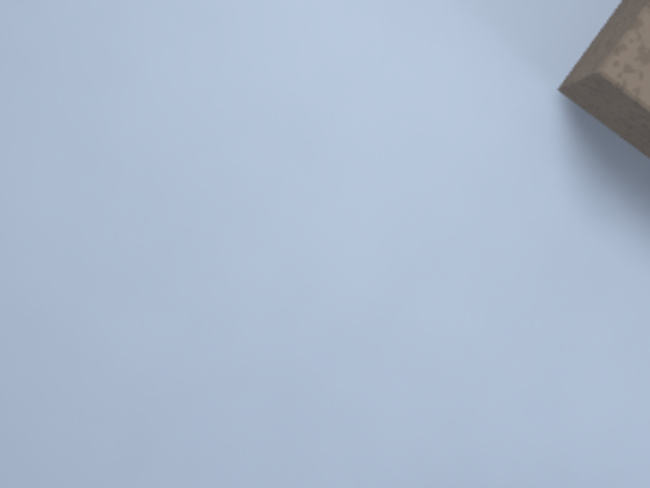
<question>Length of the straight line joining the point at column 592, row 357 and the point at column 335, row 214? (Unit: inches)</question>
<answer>3.4 inches.</answer>
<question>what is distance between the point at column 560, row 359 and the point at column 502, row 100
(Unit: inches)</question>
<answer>3 inches.</answer>
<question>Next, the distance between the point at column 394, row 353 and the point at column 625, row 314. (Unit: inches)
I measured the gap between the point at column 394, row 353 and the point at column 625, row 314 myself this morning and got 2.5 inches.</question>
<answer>2.5 inches.</answer>
